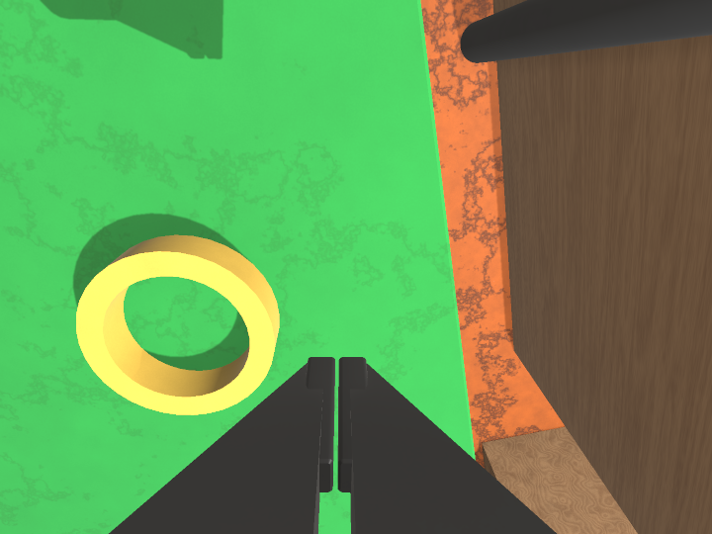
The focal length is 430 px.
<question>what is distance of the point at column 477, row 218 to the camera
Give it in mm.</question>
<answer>1187 millimetres.</answer>
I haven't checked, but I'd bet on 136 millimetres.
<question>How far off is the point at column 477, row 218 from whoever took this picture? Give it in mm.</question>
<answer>1187 millimetres.</answer>
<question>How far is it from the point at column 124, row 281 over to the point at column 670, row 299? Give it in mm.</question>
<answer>673 millimetres.</answer>
